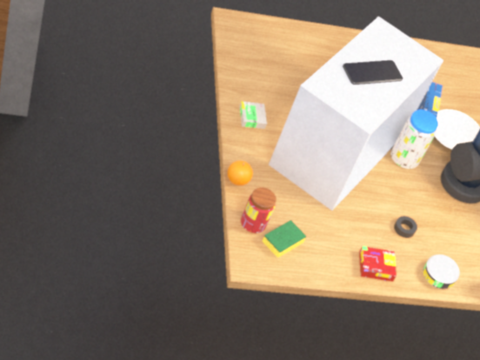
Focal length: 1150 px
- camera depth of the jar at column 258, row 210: 2.69 meters.
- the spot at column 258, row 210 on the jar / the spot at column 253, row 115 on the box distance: 0.38 meters.
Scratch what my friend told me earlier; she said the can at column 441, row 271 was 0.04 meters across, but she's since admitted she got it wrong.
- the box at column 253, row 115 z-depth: 2.98 meters.
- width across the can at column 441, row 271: 0.08 meters.
